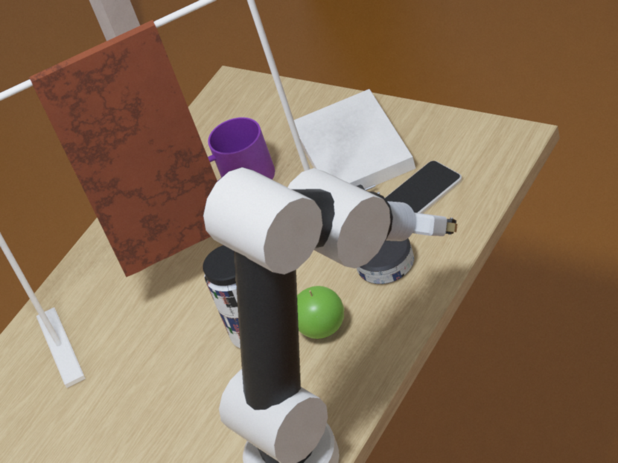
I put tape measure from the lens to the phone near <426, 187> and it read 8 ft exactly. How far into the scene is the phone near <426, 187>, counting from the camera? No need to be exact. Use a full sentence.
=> In camera coordinates, the phone near <426, 187> has a depth of 8 ft.
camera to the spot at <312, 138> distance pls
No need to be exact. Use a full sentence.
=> The spot at <312, 138> has a depth from the camera of 8 ft.
